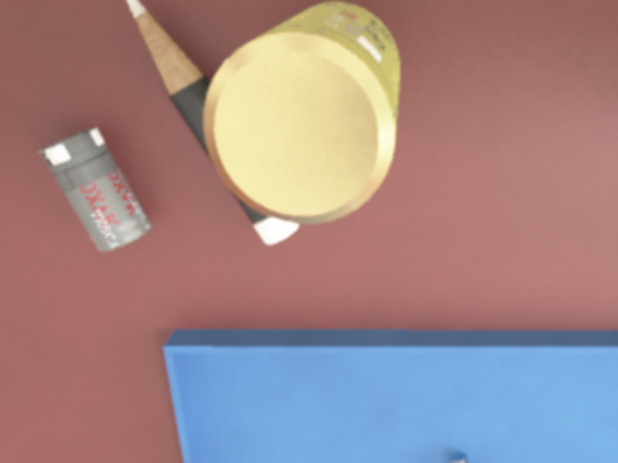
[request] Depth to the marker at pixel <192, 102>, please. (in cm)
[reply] 32.2 cm
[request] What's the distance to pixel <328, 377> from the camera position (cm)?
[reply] 38.1 cm
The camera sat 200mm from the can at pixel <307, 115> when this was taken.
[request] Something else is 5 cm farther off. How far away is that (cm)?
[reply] 25 cm
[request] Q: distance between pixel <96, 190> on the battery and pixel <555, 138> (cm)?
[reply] 20.7 cm
